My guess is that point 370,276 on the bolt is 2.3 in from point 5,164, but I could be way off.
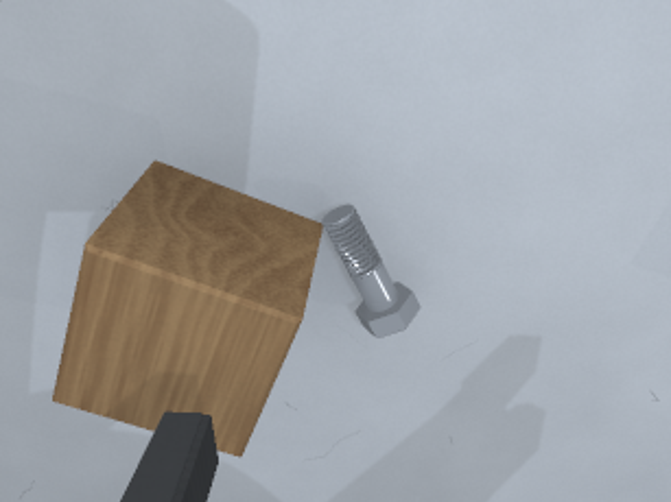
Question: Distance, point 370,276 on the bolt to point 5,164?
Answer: 3.2 in

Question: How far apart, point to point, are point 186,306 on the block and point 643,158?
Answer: 3.8 in

